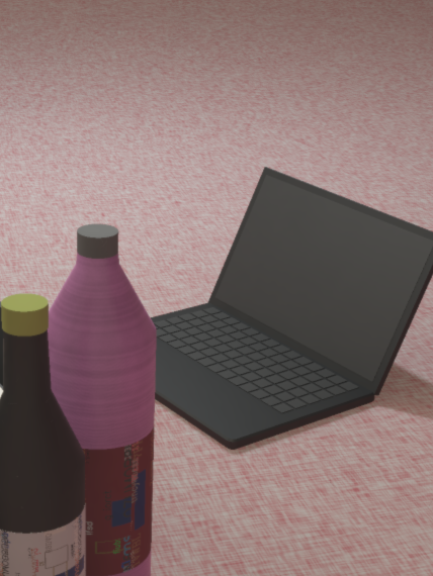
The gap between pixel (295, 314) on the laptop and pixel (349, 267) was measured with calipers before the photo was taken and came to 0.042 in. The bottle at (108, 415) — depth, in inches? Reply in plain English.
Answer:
34.7 in or so.
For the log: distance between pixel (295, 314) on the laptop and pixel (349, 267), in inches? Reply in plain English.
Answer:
About 3.5 in, going by the photo. Is 0.042 in a typo?
